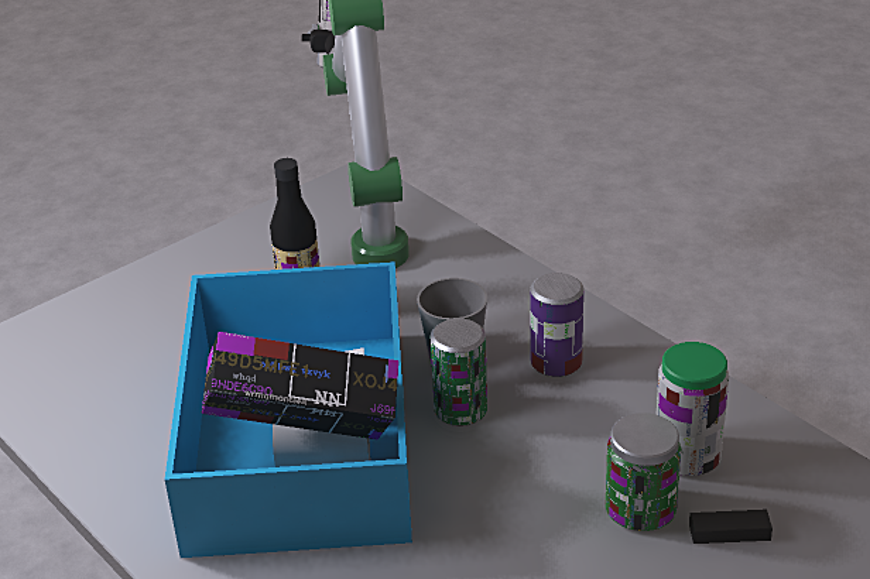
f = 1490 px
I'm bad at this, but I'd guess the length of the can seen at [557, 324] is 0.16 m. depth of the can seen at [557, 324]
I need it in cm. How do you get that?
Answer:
Physical size ≈ 13.2 cm
Opposite edges: (556, 273), (556, 376)
Size in pixels = 376 − 273 = 103 px
Depth = focal length × physical size / size in pixels = 1490 × 13.2 / 103 = 191.0 cm
